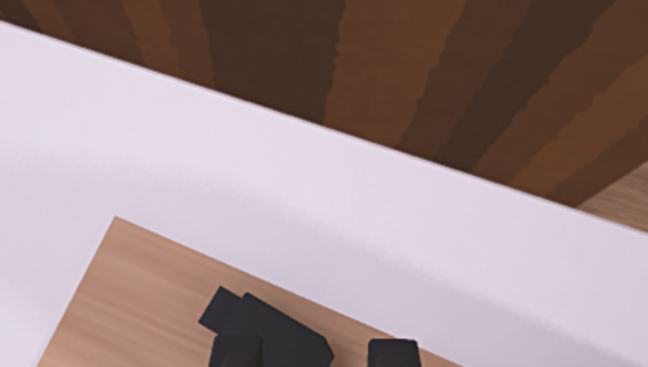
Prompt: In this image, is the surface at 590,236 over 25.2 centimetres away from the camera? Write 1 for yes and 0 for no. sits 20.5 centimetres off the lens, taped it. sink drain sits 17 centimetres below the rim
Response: 0

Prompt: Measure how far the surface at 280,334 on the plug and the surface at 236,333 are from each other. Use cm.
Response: 1.1 centimetres

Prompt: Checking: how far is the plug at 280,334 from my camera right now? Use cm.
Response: 17.8 centimetres

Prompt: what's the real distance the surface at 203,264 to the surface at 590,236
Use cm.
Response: 11 centimetres

